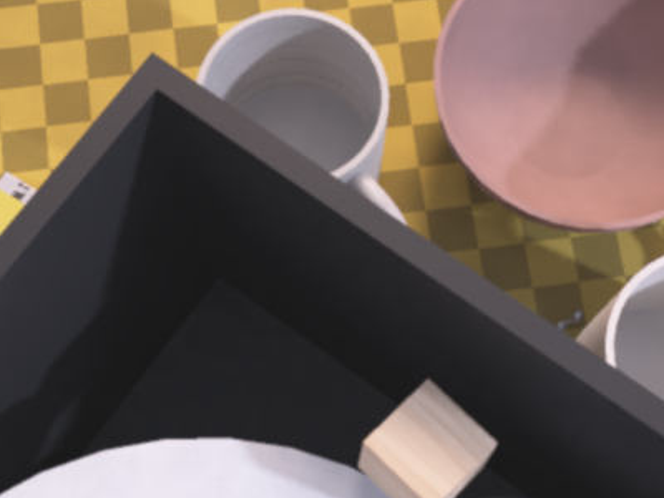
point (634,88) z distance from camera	0.596 m
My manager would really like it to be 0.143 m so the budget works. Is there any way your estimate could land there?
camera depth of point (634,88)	0.596 m
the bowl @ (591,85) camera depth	0.599 m
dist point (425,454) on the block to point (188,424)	0.209 m
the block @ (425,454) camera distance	0.365 m
